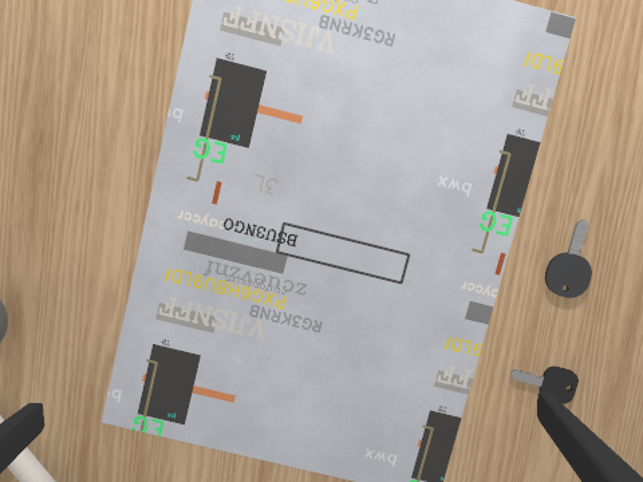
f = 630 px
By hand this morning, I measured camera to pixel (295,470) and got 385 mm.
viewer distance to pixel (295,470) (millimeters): 385
